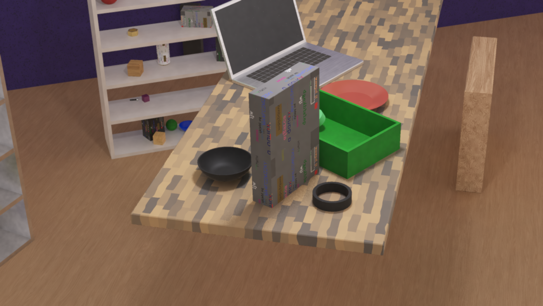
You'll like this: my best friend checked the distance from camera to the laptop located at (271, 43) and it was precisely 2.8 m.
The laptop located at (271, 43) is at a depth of 2.8 m.
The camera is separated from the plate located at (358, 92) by 2.6 m.
